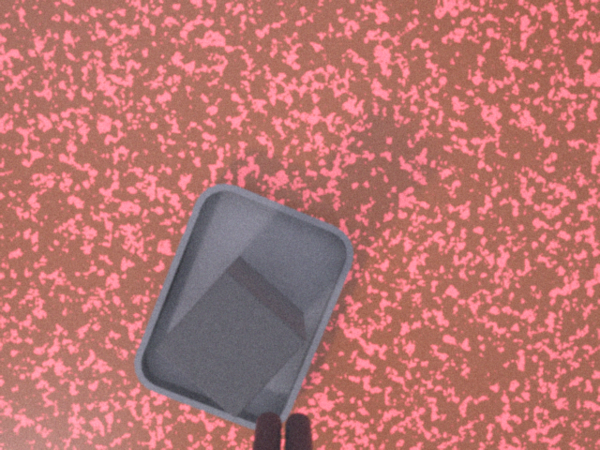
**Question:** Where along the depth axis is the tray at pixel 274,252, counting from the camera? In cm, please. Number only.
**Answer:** 26.2

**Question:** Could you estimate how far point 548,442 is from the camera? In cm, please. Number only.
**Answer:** 27.7

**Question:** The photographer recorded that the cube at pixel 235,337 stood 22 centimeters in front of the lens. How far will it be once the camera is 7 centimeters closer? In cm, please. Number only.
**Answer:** 15

